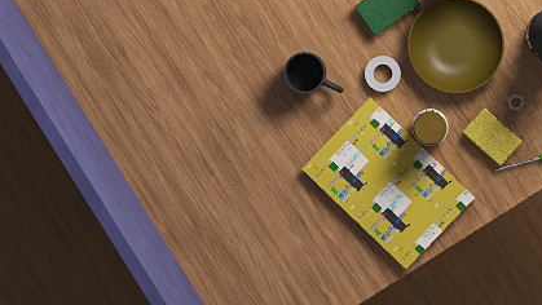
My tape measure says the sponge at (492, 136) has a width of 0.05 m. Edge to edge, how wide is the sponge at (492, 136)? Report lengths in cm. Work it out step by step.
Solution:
Real span: about 5.0 cm (given)
There's nothing to calculate: the width is 5.0 cm.
